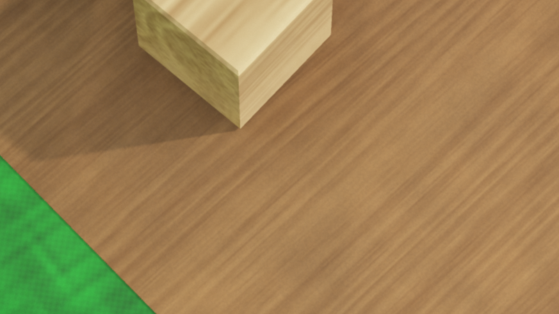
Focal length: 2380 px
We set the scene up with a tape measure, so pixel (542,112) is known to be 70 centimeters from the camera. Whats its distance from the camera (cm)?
70 centimeters.
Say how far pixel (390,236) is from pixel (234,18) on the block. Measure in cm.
~7.9 centimeters.
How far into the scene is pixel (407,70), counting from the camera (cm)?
~70.5 centimeters.
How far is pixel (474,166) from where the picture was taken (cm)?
~69.4 centimeters.
